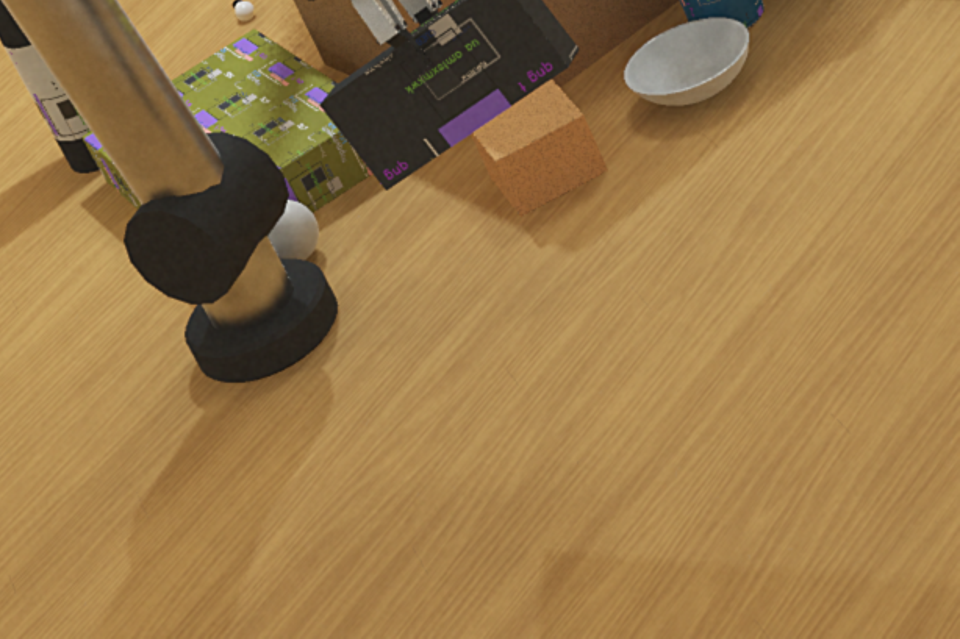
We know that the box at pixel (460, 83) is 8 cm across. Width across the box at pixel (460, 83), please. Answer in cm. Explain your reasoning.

Real size = 8.0 cm, as given
No estimate is needed, so the answer is 8.0 cm.
